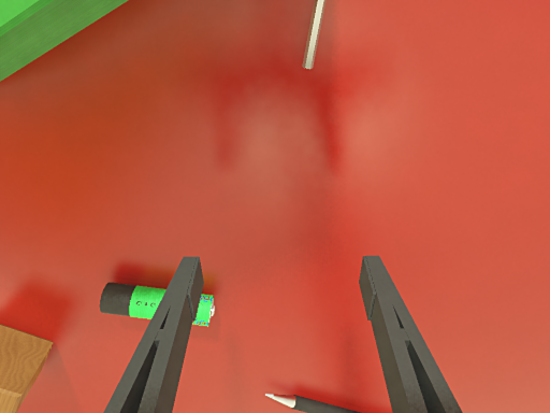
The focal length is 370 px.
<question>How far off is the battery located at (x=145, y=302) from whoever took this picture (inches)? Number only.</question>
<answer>6.7</answer>
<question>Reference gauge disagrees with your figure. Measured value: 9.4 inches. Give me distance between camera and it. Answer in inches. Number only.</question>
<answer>9.4</answer>
